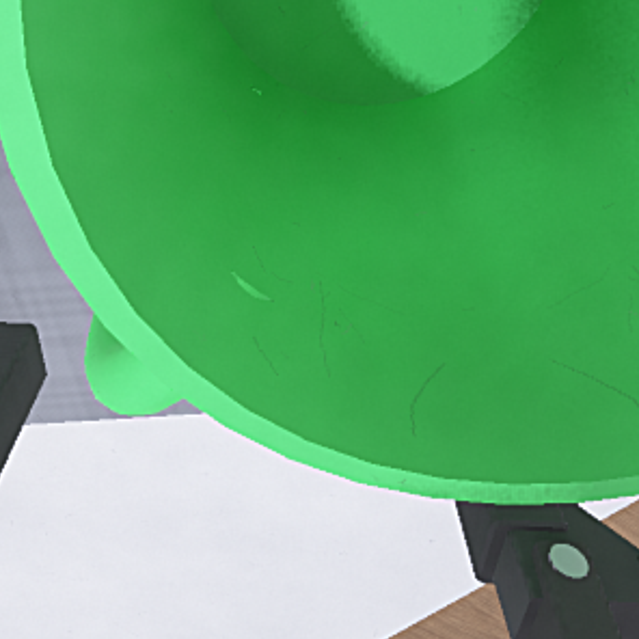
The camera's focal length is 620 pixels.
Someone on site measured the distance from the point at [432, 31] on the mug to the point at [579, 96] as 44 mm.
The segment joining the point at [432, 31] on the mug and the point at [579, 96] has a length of 44 mm.
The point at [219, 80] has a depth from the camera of 113 mm.
